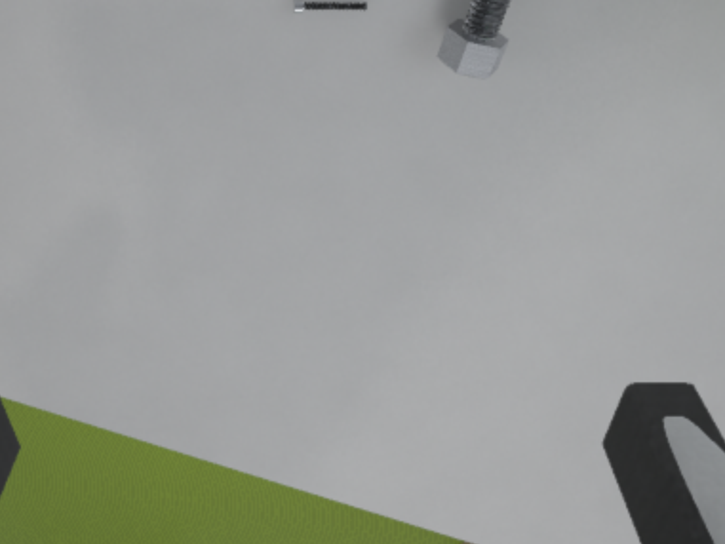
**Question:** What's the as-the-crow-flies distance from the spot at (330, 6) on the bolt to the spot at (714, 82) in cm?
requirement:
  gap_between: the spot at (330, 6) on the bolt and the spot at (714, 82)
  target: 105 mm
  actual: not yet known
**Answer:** 14.2 cm

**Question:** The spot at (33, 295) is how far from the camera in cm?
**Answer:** 29.9 cm

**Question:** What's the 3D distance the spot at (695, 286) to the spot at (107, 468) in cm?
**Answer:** 210.6 cm

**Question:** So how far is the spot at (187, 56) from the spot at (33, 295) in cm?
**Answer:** 14.3 cm

